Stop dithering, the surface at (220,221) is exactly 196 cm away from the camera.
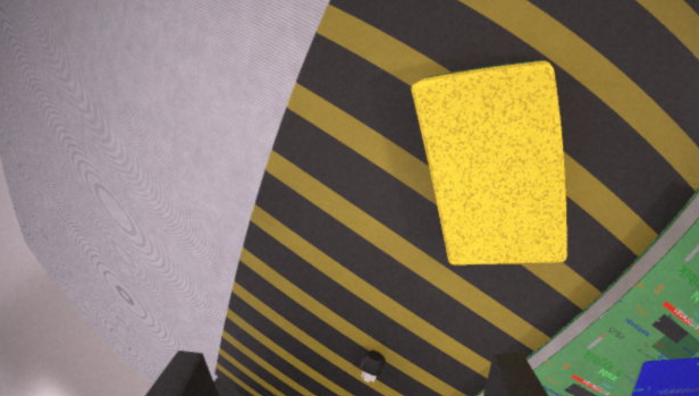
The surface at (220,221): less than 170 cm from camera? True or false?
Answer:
False.
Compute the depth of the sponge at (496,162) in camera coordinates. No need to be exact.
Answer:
About 20 cm.
